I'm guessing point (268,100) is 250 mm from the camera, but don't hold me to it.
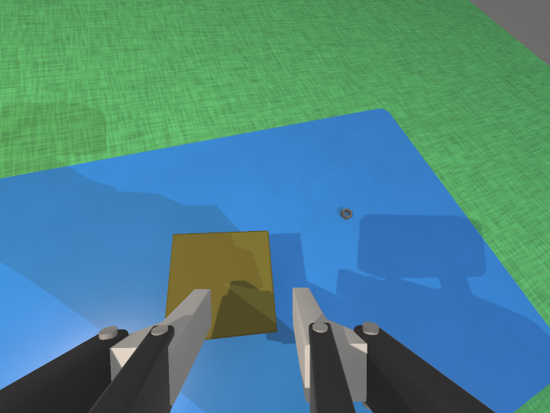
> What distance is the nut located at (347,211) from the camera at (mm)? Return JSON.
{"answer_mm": 236}
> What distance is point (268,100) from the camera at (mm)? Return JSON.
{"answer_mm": 294}
